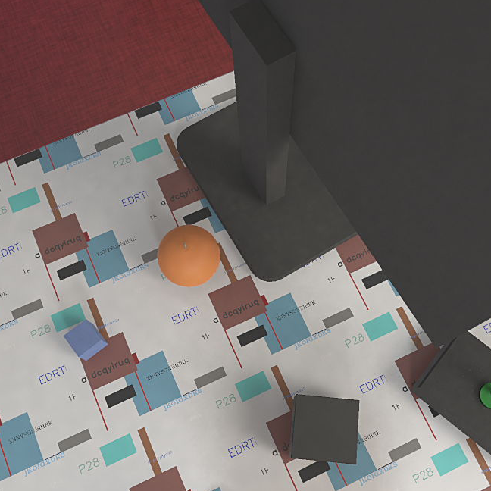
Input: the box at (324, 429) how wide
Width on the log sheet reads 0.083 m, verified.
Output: 0.083 m.
